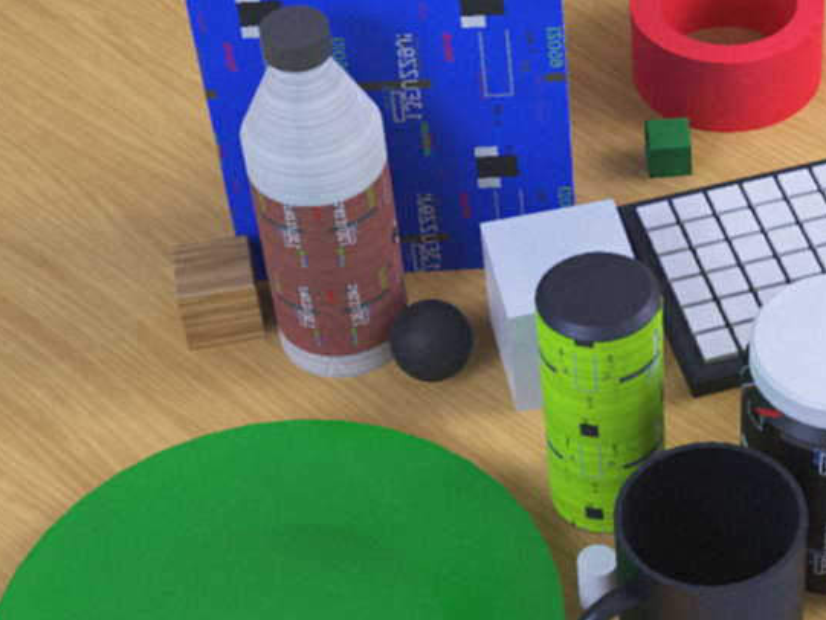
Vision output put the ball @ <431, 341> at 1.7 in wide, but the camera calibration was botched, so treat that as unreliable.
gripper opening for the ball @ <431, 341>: 1.5 in
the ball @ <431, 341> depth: 41.9 in
